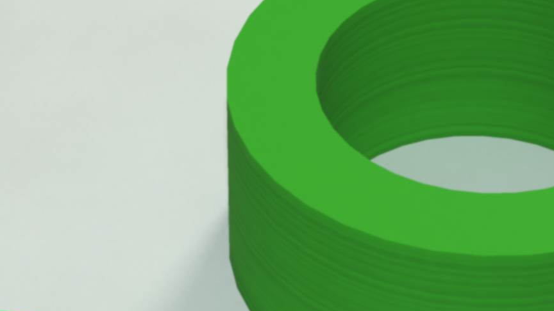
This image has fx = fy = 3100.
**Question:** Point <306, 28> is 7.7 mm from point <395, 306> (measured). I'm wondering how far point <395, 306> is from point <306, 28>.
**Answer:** 7.7 mm can't be right. It looks like about 7.7 cm.

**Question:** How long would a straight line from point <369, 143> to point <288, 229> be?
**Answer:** 7.6 cm

